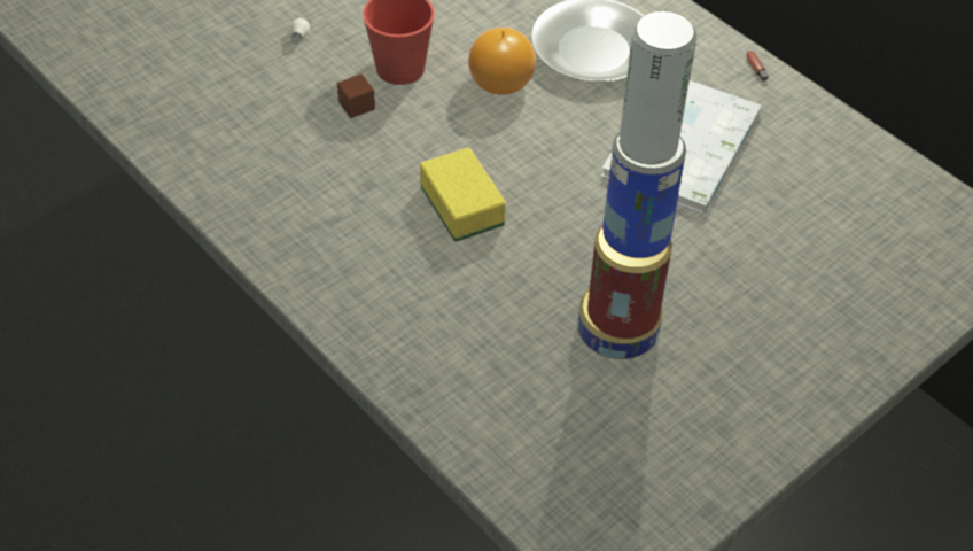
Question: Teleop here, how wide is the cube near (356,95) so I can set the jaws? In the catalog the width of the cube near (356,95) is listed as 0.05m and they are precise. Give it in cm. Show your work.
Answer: Real span = 5.0 cm (as stated)
So the width is 5.0 cm.
